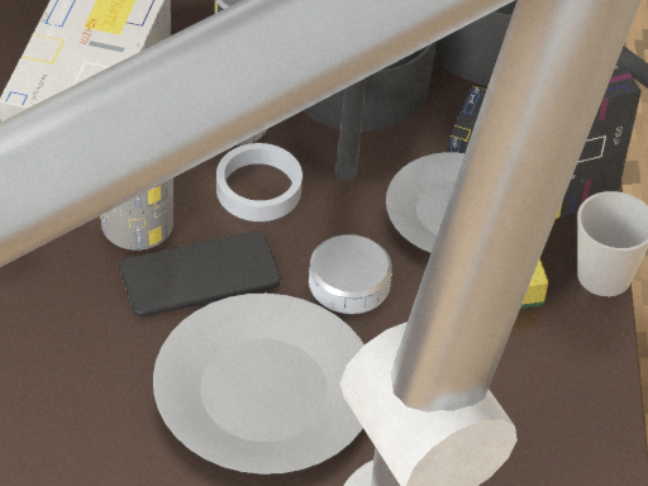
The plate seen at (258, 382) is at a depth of 2.05 m.
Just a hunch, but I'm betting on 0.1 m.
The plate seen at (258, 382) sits 2.05 m from the camera.
